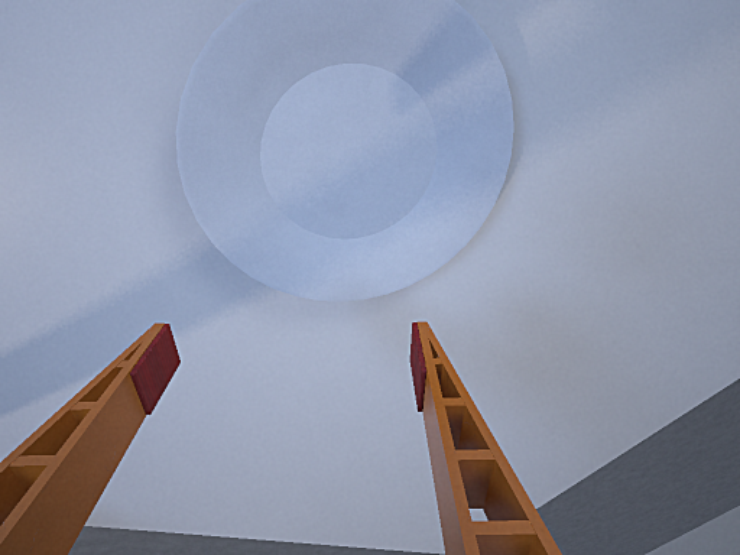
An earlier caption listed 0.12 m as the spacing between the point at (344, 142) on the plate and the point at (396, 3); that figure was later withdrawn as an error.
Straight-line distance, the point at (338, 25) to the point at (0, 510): 0.21 m.
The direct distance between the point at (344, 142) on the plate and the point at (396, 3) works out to 0.07 m.
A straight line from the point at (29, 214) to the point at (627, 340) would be 0.5 m long.
